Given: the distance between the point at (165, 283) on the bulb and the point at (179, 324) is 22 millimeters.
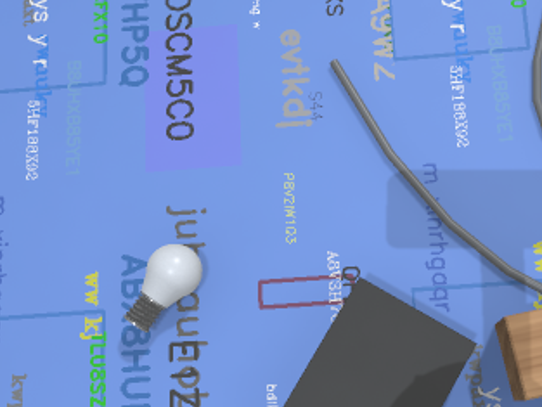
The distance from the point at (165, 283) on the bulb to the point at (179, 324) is 22 millimeters.
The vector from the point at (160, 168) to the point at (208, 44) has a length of 54 millimeters.
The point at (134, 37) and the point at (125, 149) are 48 millimeters apart.
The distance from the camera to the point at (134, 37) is 325 millimeters.
